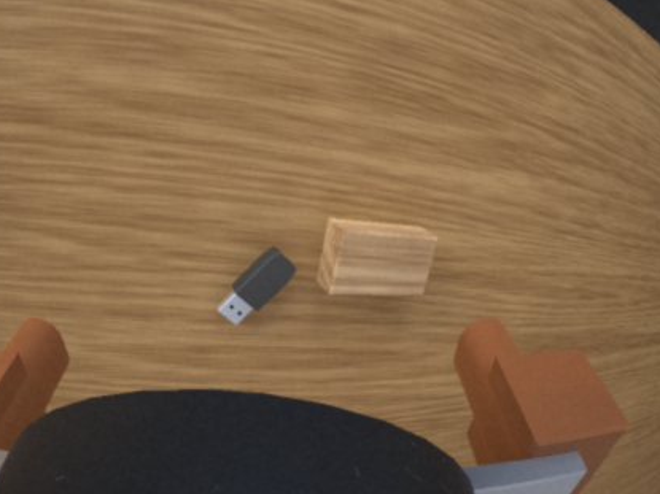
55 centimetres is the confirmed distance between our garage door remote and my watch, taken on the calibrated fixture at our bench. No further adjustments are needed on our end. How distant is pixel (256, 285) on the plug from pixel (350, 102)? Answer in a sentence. Between pixel (256, 285) on the plug and pixel (350, 102), the distance is 9.2 centimetres.
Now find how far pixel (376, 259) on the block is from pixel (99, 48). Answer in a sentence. The direct distance between pixel (376, 259) on the block and pixel (99, 48) works out to 15 centimetres.
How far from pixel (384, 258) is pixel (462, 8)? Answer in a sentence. Going straight from pixel (462, 8) to pixel (384, 258) covers 13.1 centimetres.
